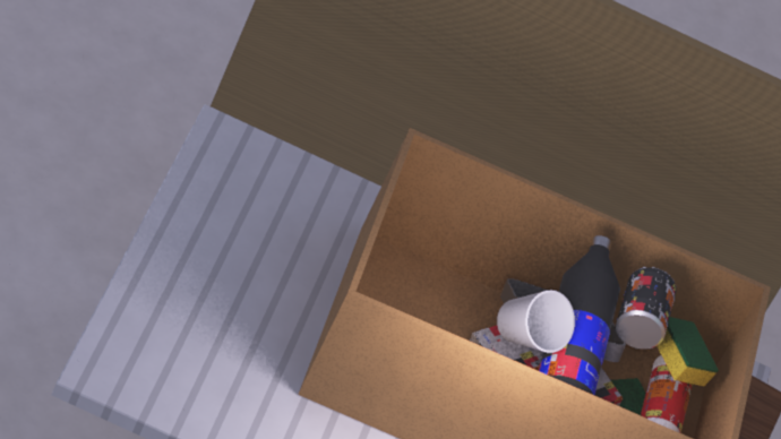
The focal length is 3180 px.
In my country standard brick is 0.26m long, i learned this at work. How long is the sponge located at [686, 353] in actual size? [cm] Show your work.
Distance from the camera ≈ 477.7 cm
Endpoints: (669, 322), (701, 385)
Apparent span = √((701 − 669)² + (385 − 322)²) = 71 px
True span = distance from the camera × apparent span / focal length = 477.7 × 71 / 3180 = 10.7 cm
